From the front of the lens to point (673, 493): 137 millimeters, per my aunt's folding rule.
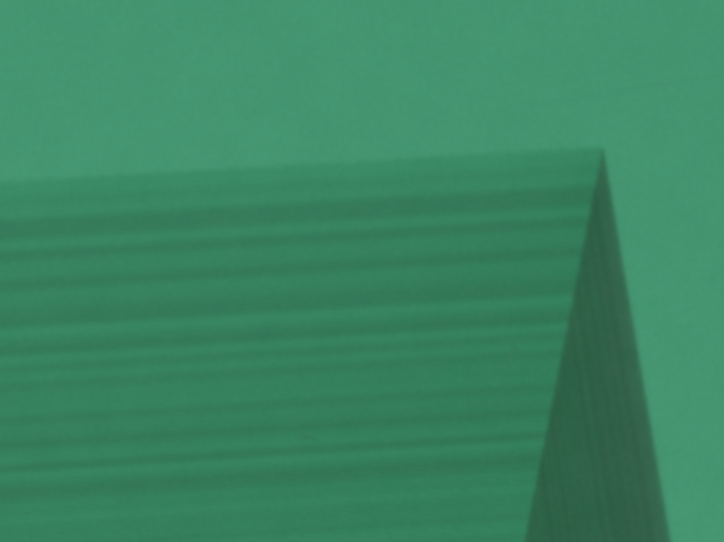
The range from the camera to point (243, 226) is 152 millimeters.
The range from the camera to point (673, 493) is 137 millimeters.
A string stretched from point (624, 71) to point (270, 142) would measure 21 millimeters.
